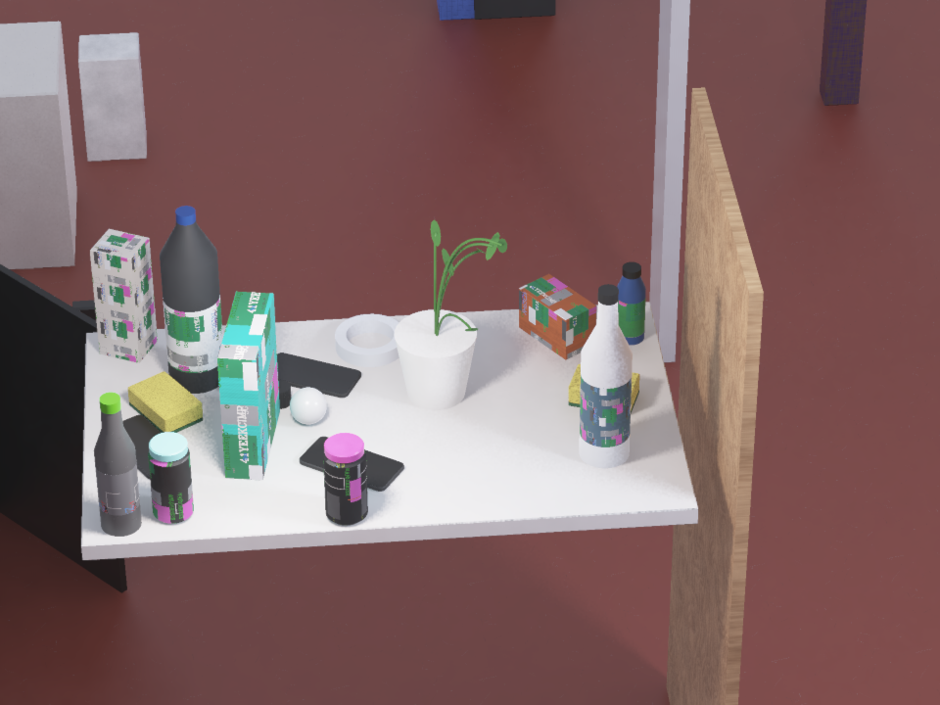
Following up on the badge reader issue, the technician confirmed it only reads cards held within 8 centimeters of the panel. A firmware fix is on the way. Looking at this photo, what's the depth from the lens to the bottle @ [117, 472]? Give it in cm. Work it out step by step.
True span: about 5.8 cm
Edges: (95, 466), (135, 462)
Span in pixels = sqrt((135 - 95)^2 + (466 - 462)^2) = 40 px
Focal length: about 3080 px
Depth = focal length * true span / span in pixels = 3080 * 5.8 / 40 = 446.6 cm
